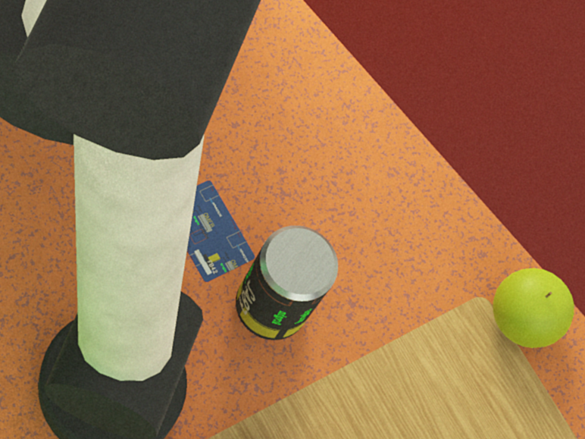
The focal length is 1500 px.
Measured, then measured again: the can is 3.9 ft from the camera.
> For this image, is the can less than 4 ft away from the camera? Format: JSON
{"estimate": true}
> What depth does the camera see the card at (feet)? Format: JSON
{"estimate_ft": 4.3}
